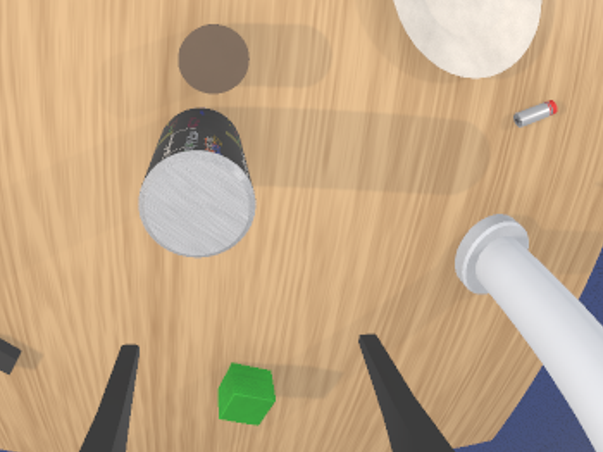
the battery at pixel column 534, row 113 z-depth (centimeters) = 36.8
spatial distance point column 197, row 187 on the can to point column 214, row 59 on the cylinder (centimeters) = 10.5
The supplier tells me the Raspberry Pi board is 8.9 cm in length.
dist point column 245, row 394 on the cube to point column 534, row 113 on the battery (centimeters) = 40.1
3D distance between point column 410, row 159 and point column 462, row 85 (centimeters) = 8.4
